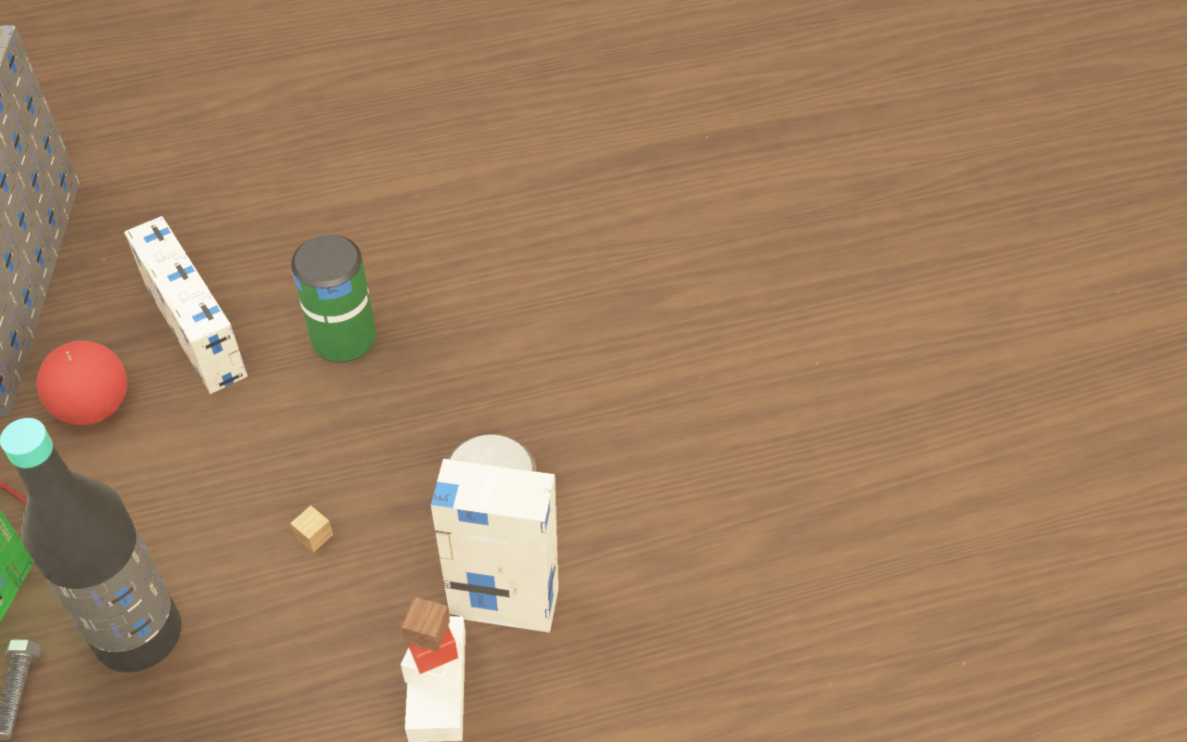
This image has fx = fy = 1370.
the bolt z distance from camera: 45 in
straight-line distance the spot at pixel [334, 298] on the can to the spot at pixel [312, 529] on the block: 9 in
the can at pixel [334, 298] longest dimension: 5 in
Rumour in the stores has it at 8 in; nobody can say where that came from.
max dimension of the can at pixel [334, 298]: 5 in
